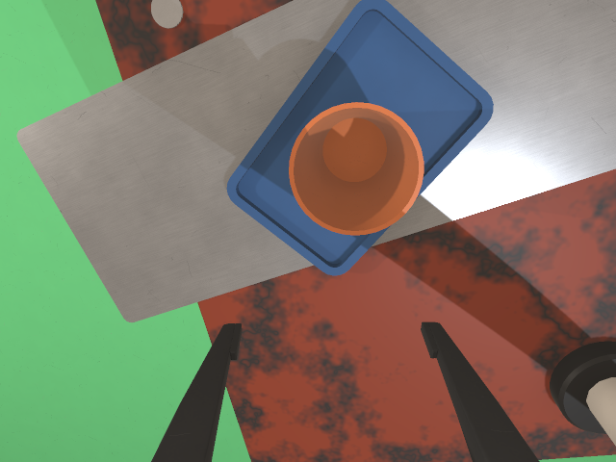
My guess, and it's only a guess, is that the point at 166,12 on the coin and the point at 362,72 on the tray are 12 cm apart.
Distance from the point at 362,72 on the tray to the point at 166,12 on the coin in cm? 15.7 cm
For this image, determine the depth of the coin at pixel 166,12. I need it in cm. 31.6 cm
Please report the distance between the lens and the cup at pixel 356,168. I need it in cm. 33.5 cm
